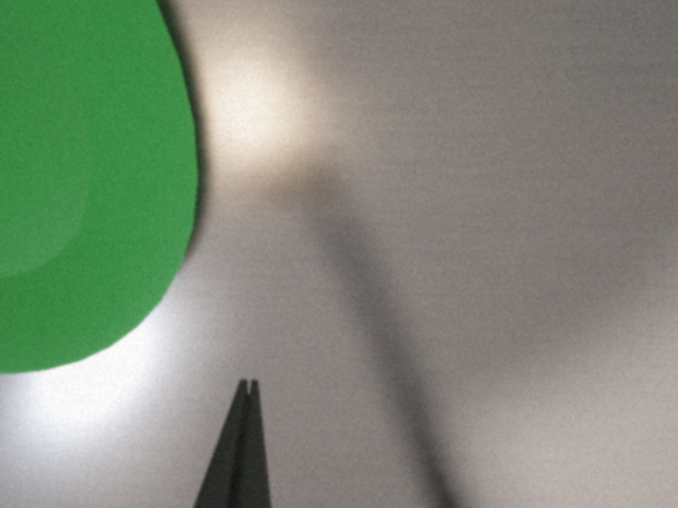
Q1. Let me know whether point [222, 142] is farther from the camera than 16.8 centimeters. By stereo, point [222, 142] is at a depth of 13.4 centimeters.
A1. No.

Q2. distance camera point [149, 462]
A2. Around 19.4 centimeters.

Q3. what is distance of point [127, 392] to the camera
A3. Around 17.3 centimeters.

